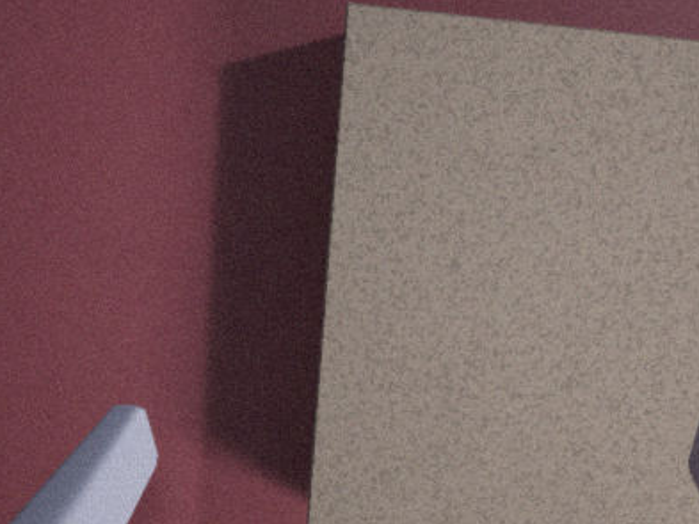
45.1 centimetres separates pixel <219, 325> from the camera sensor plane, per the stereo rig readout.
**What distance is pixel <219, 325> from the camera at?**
45.1 centimetres

